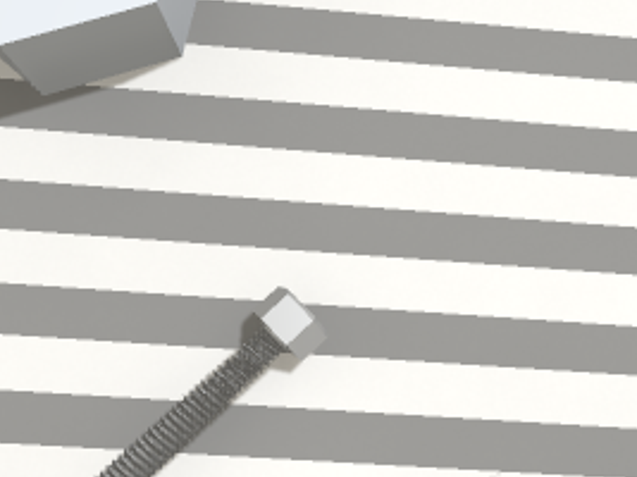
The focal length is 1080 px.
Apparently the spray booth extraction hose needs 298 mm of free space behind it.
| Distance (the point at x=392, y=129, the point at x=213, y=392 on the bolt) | 50 mm |
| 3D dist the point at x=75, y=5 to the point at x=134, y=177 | 28 mm |
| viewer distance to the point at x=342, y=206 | 173 mm |
